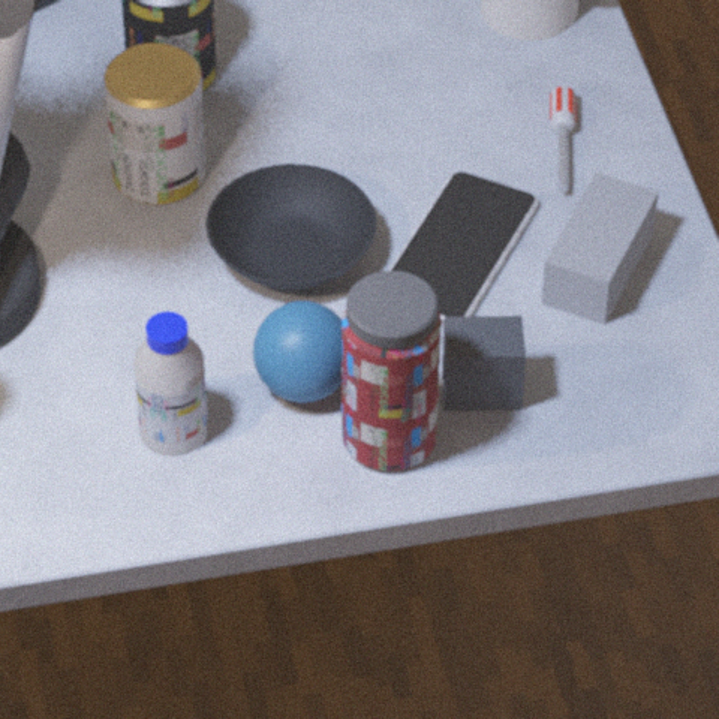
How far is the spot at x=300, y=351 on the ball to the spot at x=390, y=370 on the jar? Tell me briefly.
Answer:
Roughly 0.1 metres in a straight line.
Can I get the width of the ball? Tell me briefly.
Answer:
About 0.06 metres.
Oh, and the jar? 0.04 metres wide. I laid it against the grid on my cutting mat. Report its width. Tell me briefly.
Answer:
0.04 metres
